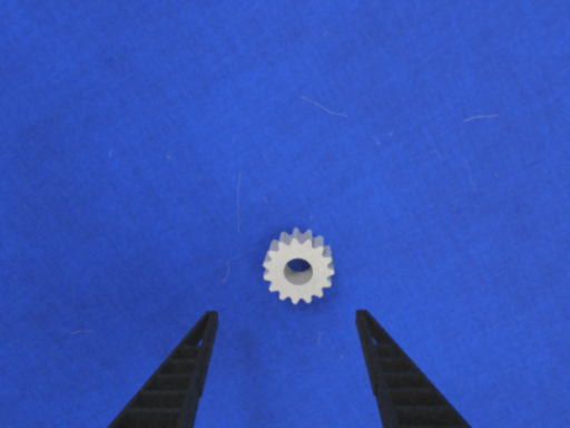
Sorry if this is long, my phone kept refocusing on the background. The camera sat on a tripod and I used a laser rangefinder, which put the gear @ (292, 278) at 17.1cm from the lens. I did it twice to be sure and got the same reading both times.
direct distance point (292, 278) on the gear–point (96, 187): 9cm.
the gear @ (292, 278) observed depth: 17.1cm.
